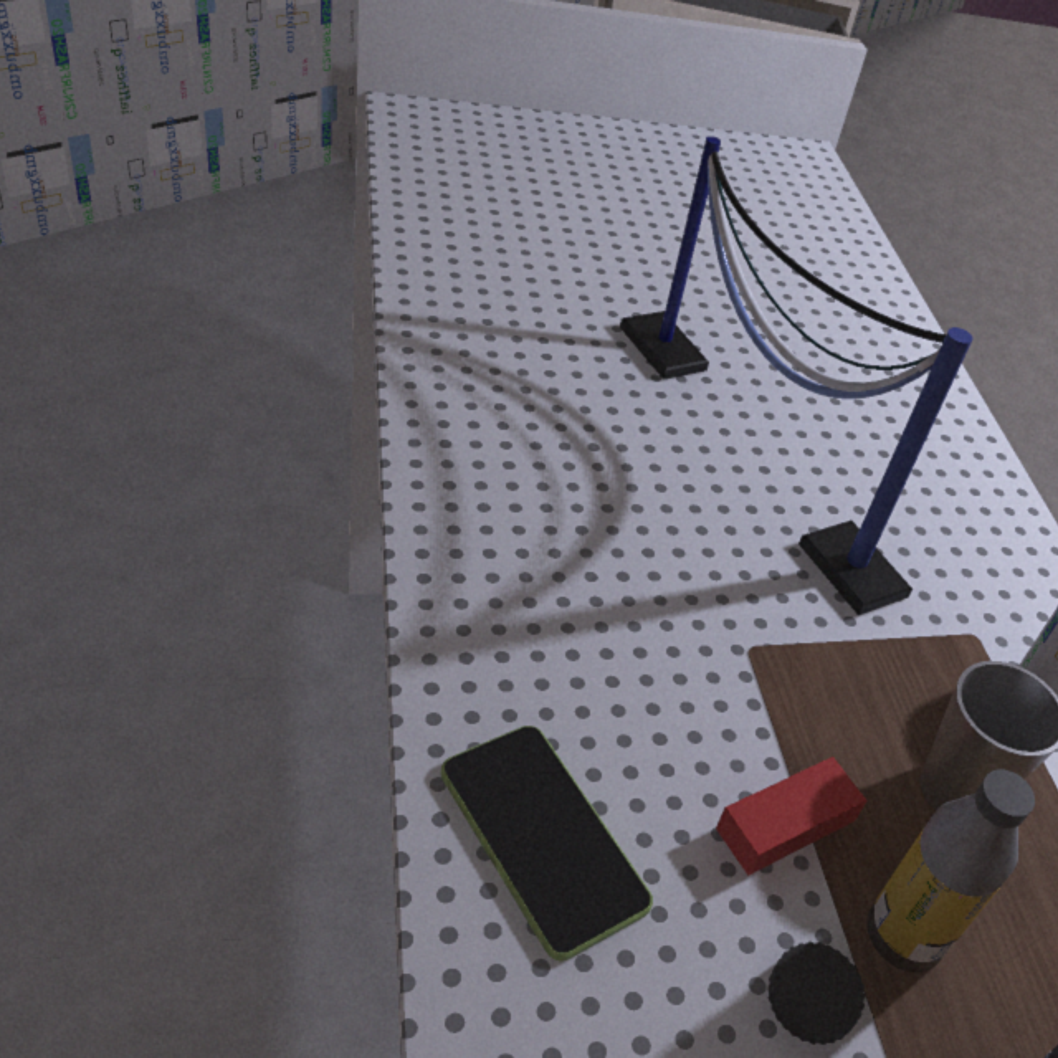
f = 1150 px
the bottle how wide 2 inches
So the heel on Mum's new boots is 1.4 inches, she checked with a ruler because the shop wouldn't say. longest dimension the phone 6.1 inches
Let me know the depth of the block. 30.2 inches
